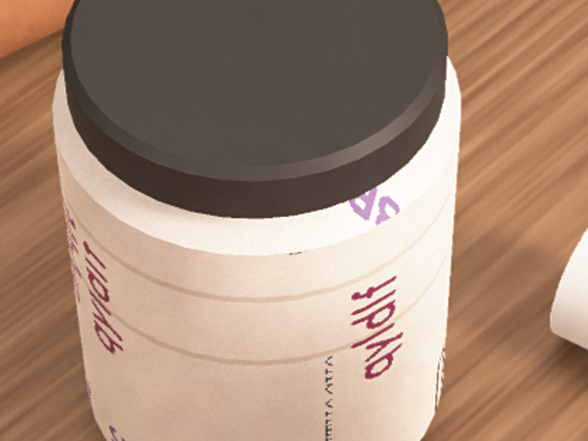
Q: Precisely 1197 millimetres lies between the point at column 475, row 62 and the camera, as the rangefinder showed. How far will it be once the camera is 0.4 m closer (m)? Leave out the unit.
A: 0.797
